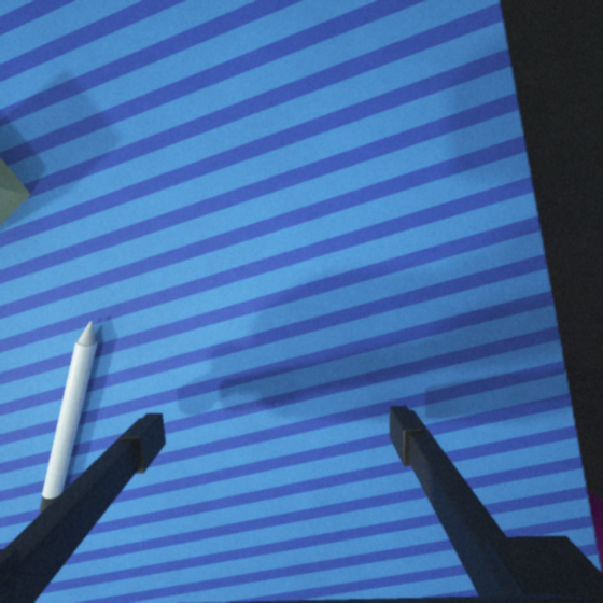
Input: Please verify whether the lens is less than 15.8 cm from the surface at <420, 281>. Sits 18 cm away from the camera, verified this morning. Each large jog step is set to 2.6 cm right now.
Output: No
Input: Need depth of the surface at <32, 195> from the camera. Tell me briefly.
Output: Depth: 19 cm.
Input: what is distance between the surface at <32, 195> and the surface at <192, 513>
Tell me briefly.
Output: 25.6 cm
